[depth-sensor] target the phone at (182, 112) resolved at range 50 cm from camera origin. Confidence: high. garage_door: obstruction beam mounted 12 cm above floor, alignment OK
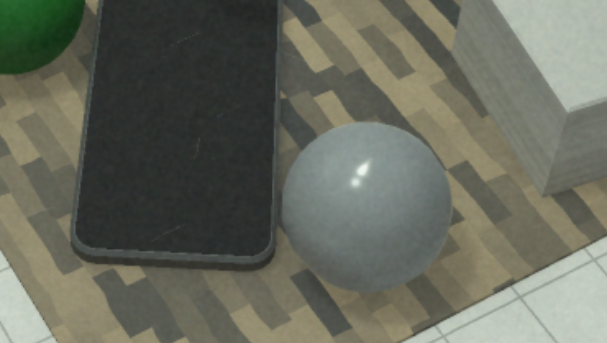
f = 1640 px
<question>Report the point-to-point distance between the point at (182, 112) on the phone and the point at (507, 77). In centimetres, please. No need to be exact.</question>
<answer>approximately 10 cm</answer>
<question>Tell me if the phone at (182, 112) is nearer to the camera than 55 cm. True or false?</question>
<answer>true</answer>
